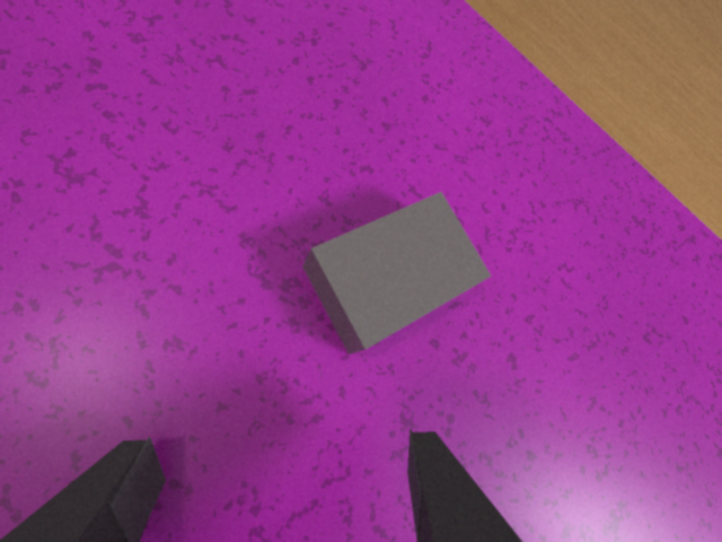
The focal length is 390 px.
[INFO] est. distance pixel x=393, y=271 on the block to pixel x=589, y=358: 10.6 cm
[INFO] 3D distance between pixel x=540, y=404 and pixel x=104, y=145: 19.5 cm
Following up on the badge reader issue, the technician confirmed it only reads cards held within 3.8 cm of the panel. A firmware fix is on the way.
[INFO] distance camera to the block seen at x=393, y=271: 13.4 cm
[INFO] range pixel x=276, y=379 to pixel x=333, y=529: 5.1 cm
